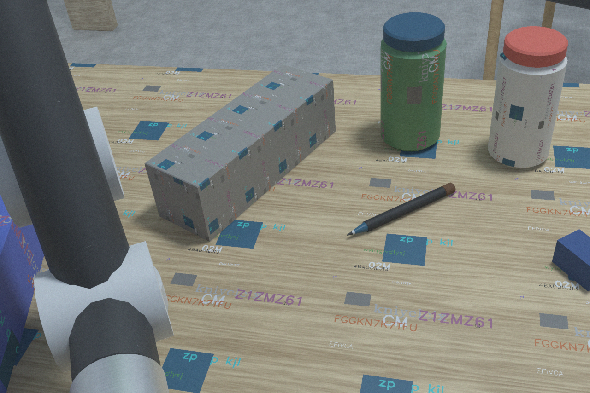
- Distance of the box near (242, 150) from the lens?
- 63 centimetres
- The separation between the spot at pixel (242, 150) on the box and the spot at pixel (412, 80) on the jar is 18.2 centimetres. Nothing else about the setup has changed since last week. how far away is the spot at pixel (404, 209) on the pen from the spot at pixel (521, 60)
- 17.2 centimetres
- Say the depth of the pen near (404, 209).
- 63.8 centimetres
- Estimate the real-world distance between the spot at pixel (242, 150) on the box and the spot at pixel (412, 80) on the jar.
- 18.2 centimetres
